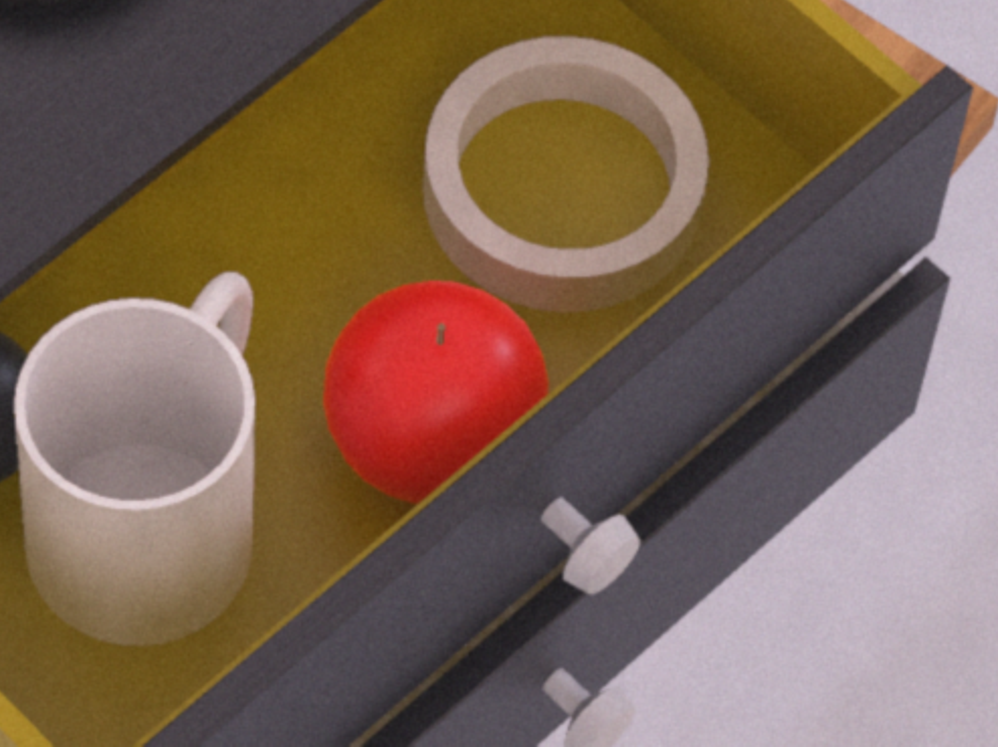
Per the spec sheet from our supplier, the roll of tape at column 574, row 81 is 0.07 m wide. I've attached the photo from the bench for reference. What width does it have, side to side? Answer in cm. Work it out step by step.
Real size = 7.0 cm (as stated)
There's nothing to calculate: the width is 7.0 cm.
